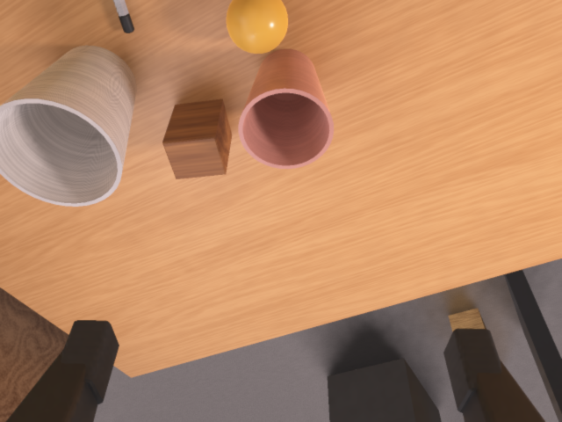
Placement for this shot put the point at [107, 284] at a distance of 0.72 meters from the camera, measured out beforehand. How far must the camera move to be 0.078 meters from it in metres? 0.642
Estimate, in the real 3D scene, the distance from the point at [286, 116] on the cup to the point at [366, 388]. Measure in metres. 2.58
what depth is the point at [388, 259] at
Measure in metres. 0.672
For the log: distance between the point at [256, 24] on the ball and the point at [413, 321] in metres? 2.373
